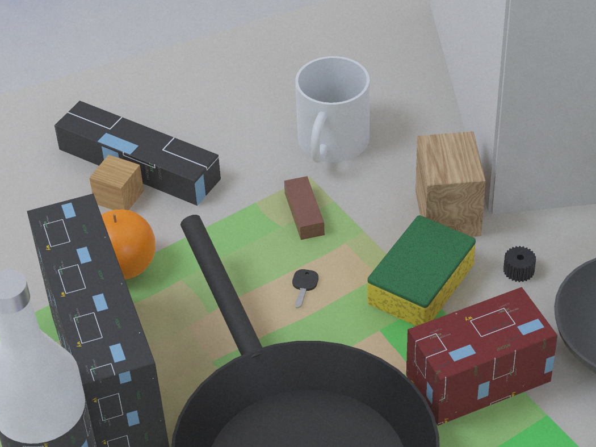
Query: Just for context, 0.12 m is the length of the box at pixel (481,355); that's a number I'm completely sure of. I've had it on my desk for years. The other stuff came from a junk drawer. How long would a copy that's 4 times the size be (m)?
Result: 0.48
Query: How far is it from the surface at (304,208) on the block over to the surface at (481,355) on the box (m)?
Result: 0.25
